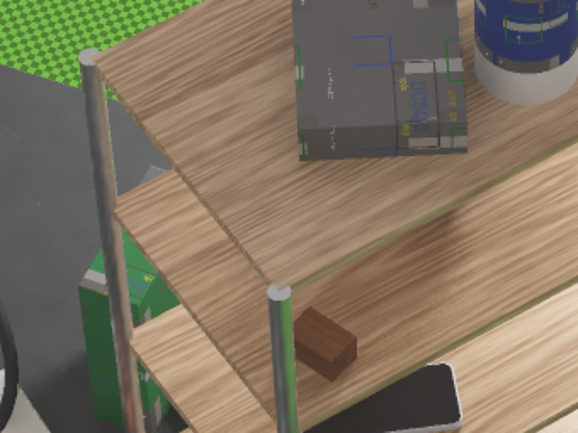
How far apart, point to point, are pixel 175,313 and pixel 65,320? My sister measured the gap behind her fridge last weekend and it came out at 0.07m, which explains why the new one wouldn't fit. The Euclidean distance from pixel 175,313 to pixel 65,320 measures 0.28m.
